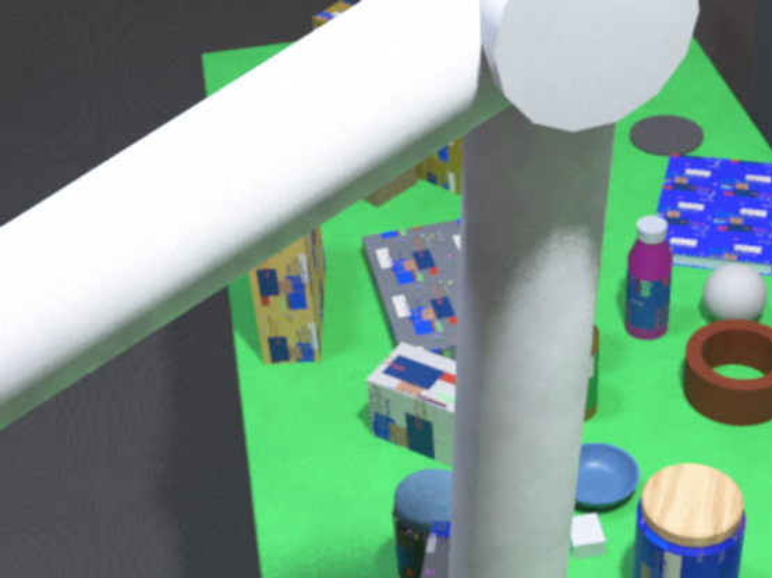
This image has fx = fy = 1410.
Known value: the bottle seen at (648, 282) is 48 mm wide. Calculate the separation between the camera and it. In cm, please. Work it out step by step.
Real span = 4.8 cm (given)
Endpoints: (626, 277), (670, 279)
Span in the image = √((670 − 626)² + (279 − 277)²) = 44 px
Distance = focal length × real span ÷ span in the image = 1410 × 4.8 ÷ 44 = 153.8 cm
